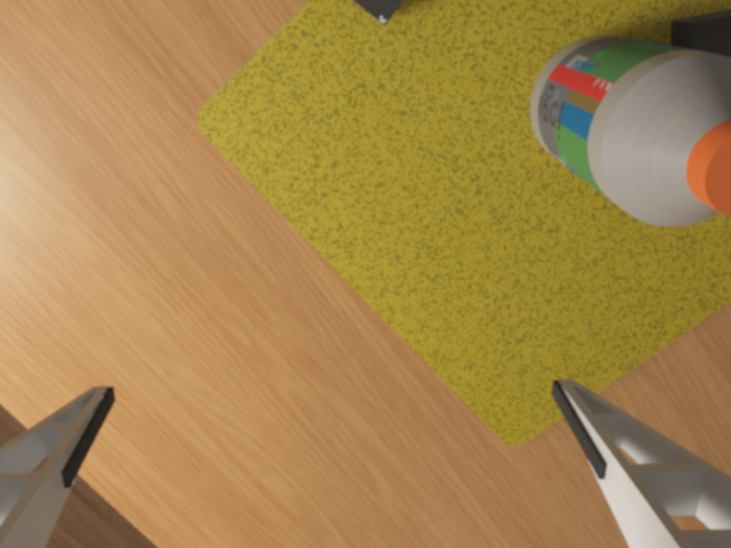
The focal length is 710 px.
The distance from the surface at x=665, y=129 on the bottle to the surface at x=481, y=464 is 264 mm.
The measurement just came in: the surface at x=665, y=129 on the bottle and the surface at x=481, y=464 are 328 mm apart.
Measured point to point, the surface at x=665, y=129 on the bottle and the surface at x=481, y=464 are 328 mm apart.
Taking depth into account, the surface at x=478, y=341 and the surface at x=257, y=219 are 181 mm apart.
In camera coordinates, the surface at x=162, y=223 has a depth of 473 mm.
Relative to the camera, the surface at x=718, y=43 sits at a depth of 418 mm.
